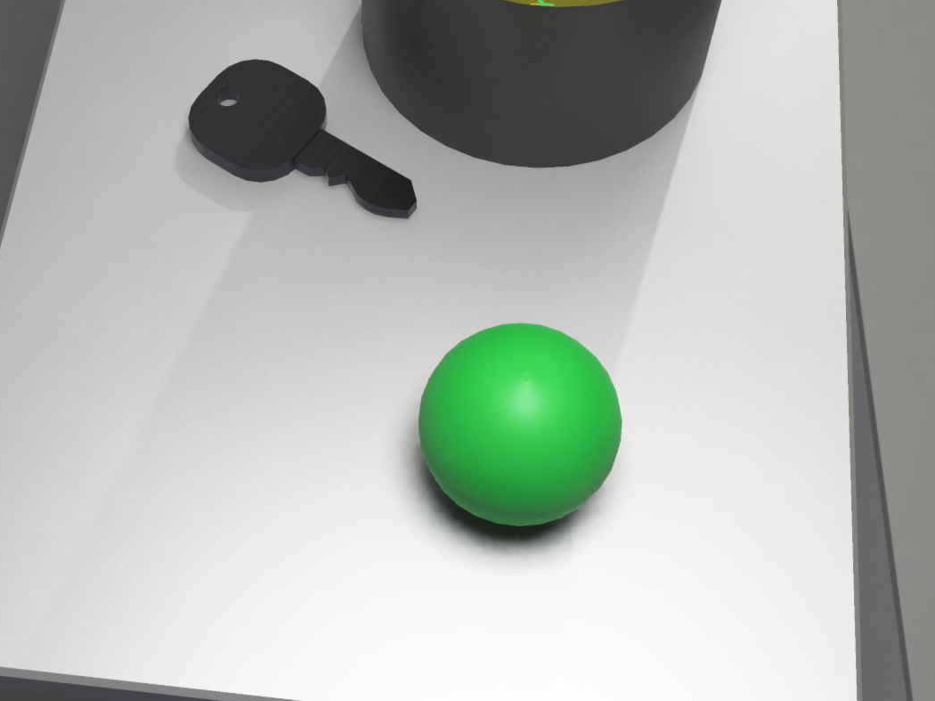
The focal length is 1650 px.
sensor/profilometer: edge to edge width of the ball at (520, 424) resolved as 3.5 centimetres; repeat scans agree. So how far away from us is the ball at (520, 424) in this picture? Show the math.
Actual size ~ 3.5 cm (your figure)
Endpoints: (448, 352), (591, 496)
Apparent size = sqrt((591 - 448)**2 + (496 - 352)**2) = 203 px
Distance from the camera = focal length * actual size / apparent size = 1650 * 3.5 / 203 = 28.4 cm
